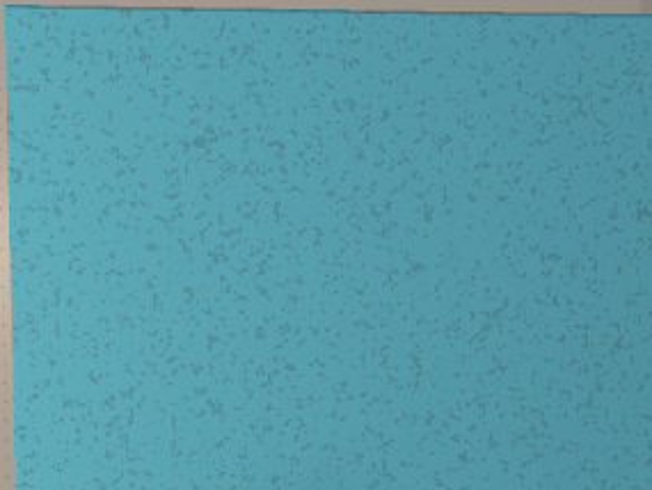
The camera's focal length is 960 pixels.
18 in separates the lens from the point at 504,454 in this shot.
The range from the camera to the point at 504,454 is 18 in.
